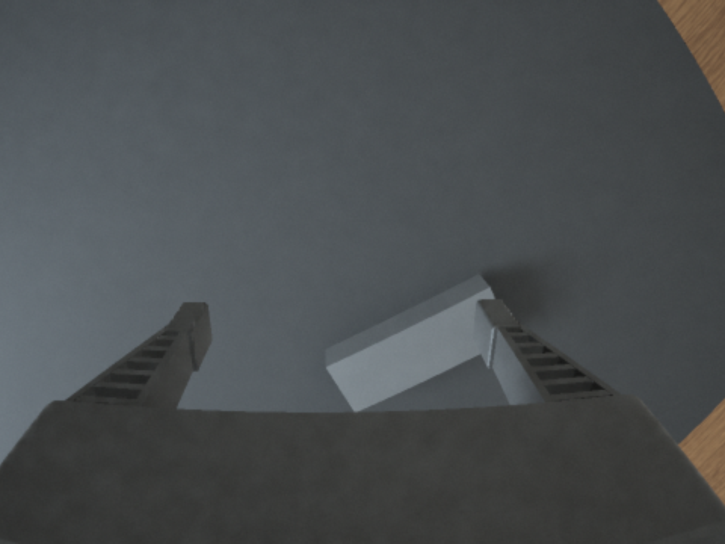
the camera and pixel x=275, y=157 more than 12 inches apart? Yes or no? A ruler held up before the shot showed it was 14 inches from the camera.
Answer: yes
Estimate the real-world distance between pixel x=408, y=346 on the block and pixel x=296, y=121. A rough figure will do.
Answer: 8 inches
